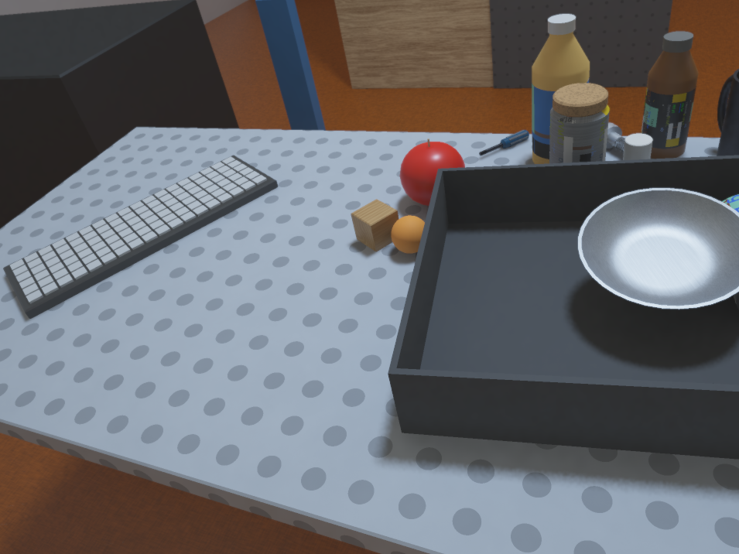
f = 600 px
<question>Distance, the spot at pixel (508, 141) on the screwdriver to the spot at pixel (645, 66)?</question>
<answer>198.4 centimeters</answer>
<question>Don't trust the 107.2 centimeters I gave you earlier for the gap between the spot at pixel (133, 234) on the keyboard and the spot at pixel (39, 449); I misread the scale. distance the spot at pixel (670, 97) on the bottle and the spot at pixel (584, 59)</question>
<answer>10.8 centimeters</answer>
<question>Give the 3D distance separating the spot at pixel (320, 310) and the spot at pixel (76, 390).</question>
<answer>25.9 centimeters</answer>
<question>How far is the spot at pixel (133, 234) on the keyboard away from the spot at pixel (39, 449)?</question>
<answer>105.3 centimeters</answer>
